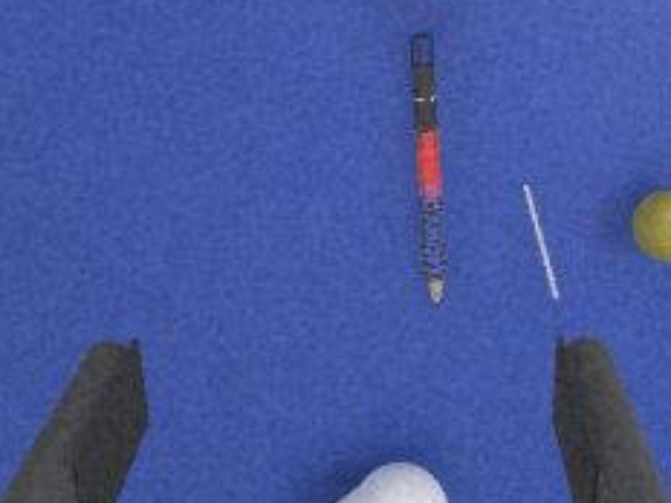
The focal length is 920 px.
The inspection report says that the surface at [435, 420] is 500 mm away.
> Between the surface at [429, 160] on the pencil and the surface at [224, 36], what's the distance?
I get 112 mm.
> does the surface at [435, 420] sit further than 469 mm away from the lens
Yes
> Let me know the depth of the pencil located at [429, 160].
430 mm from the camera.
